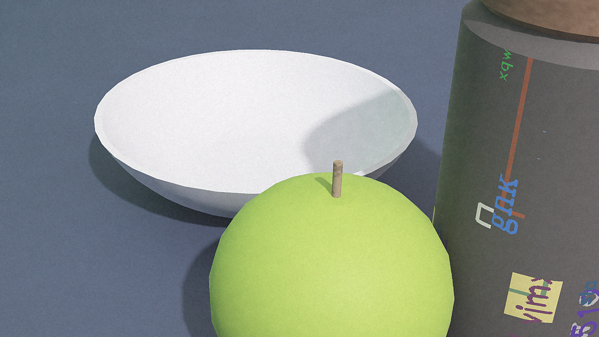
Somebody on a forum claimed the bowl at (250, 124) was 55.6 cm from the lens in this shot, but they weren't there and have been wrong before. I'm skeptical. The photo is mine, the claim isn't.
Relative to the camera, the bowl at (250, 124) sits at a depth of 36.1 cm.
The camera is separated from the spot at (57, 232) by 29.1 cm.
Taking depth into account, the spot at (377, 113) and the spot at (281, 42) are 15.1 cm apart.
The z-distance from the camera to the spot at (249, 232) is 19.7 cm.
